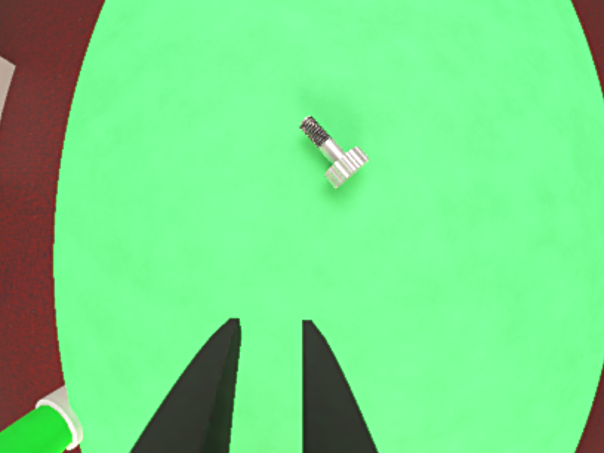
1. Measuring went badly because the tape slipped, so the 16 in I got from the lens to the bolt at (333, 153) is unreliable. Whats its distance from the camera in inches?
Around 12.3 in.
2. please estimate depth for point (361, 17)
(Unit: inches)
It's roughly 14 in from the lens.
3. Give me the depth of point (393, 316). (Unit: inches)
Roughly 13.3 in from the viewpoint.
